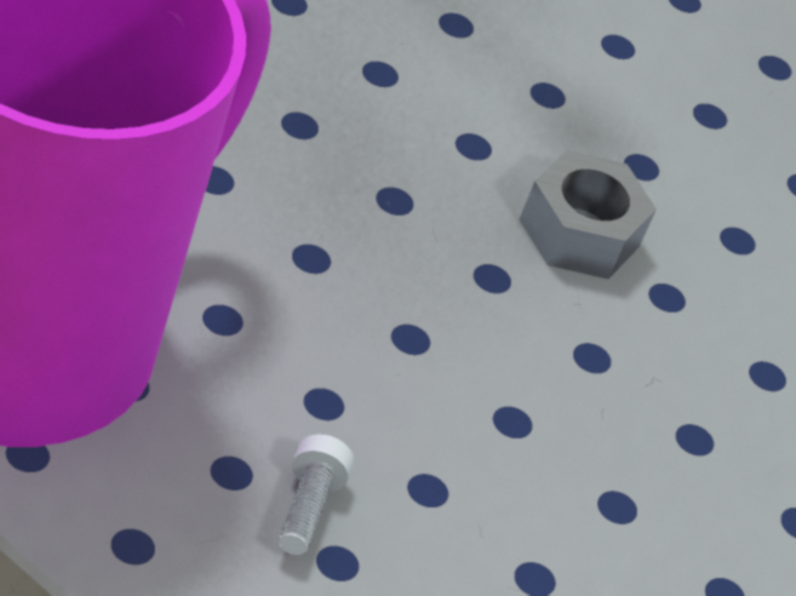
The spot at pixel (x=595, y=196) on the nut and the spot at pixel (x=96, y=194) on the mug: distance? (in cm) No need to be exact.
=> 22 centimeters or so.
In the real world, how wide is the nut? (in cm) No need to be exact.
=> About 3 centimeters across.
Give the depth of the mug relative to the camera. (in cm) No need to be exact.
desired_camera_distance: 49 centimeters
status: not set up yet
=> Looks like 69 centimeters.
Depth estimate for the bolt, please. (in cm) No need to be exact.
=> That's 76 centimeters.
